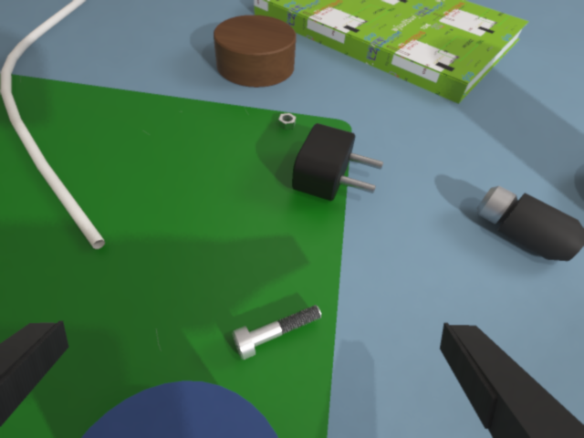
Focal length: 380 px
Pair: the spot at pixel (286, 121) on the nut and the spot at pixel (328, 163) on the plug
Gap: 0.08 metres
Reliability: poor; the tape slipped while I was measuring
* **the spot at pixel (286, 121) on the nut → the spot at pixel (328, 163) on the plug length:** 0.06 metres
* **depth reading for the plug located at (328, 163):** 0.18 metres
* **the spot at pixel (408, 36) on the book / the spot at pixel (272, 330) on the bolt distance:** 0.25 metres
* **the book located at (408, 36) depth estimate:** 0.29 metres
